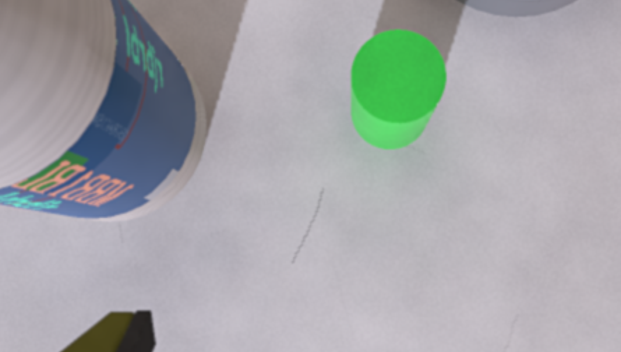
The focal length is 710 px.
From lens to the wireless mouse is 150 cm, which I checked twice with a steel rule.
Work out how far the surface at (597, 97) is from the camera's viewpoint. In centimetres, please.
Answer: 20.8
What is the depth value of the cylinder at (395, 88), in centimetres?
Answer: 17.2
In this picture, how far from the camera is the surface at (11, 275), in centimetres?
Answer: 21.2
